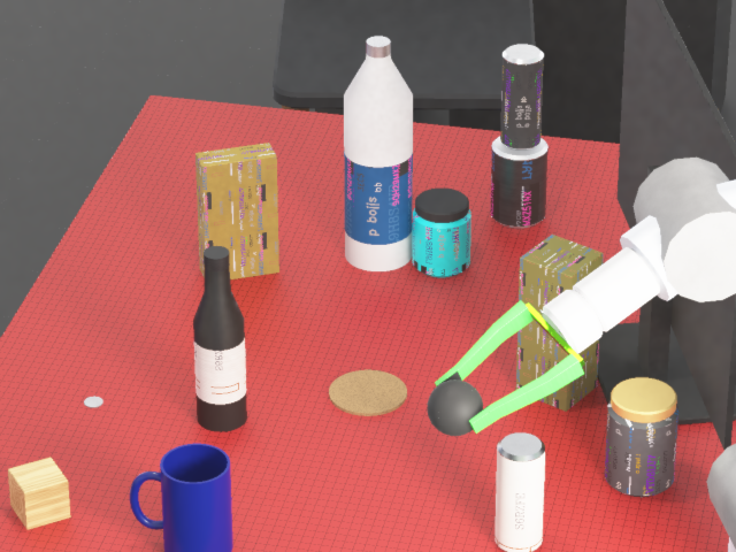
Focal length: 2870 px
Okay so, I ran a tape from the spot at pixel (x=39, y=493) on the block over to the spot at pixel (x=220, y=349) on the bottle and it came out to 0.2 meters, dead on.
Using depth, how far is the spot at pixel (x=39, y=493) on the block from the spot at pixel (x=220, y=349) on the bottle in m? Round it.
0.2 meters

